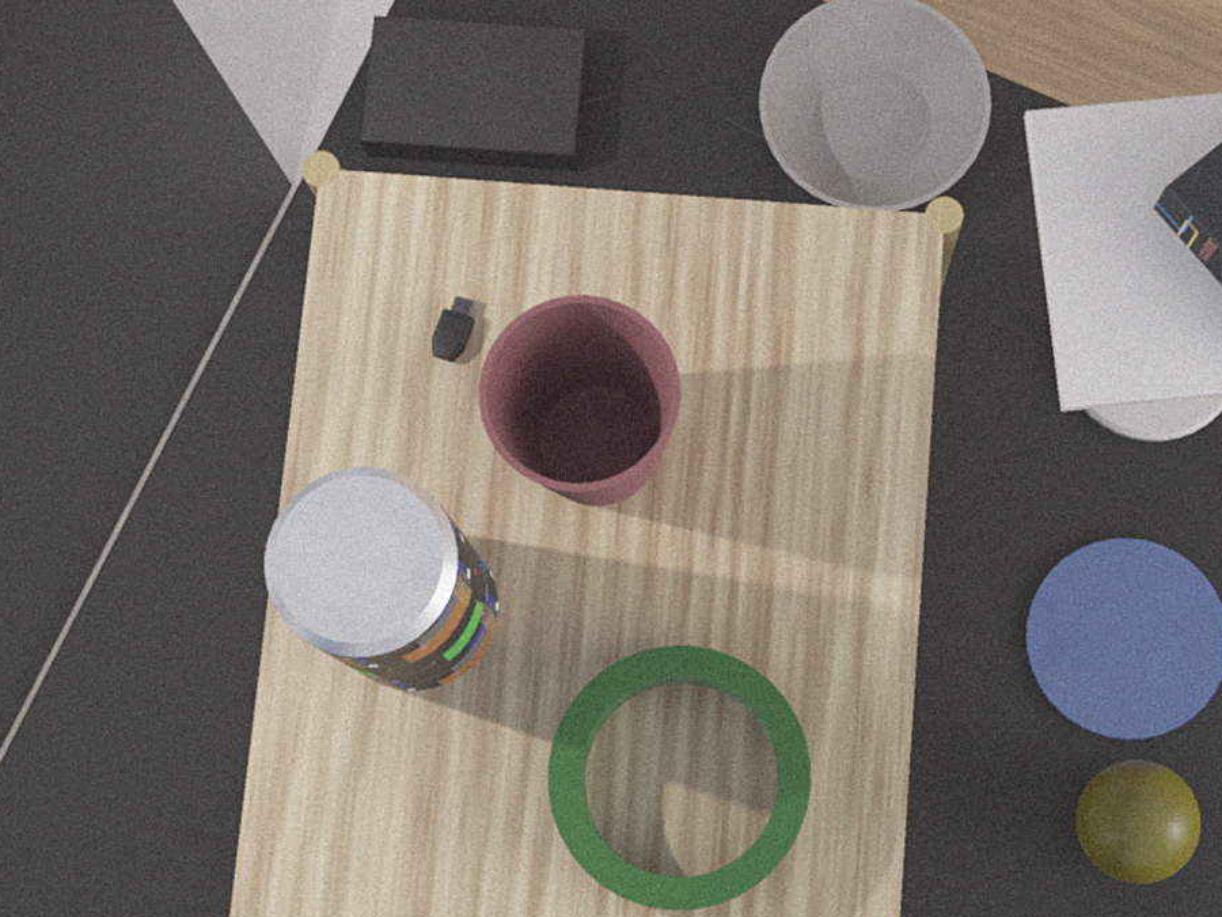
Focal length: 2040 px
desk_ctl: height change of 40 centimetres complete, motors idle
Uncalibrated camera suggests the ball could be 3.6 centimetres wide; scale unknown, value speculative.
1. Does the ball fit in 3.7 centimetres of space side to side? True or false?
False
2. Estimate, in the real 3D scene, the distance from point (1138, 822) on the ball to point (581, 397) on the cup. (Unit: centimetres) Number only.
31.9
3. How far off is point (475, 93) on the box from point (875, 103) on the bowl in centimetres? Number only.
20.1
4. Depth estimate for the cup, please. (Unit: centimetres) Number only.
82.7
